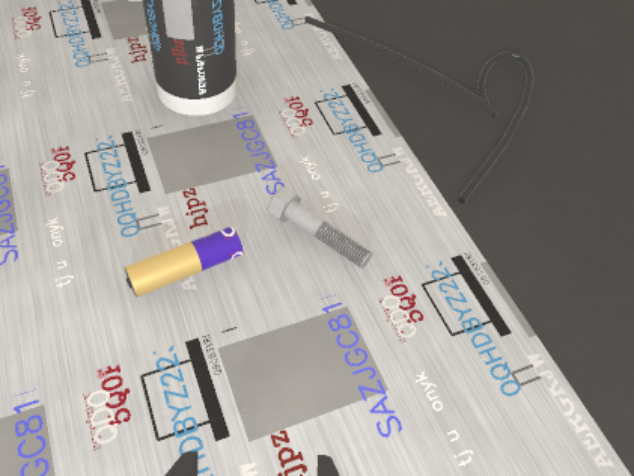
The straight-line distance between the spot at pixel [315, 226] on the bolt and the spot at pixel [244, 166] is 7.5 cm.
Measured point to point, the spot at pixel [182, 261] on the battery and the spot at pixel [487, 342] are 17.5 cm apart.
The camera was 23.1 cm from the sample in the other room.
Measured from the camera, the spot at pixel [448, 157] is 41.8 cm away.
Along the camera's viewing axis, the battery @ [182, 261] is 32.7 cm out.
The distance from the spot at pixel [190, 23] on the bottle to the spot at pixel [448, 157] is 19.4 cm.
